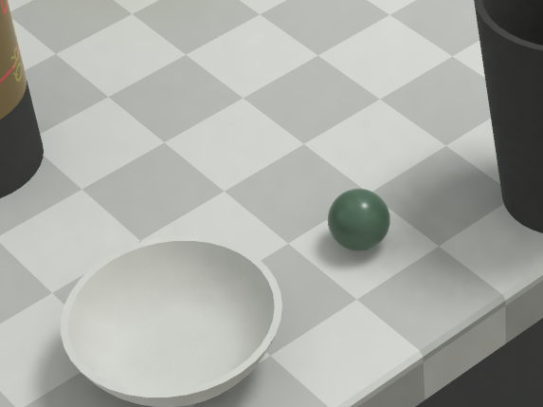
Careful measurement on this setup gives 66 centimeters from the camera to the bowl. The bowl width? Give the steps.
Depth = 66.0 cm, as given
Opposite edges: (61, 321), (280, 321)
Apparent size = 280 - 61 = 219 px
Focal length ≈ 1730 px
Real size = depth * apparent size / focal length = 66.0 * 219 / 1730 = 8.4 cm
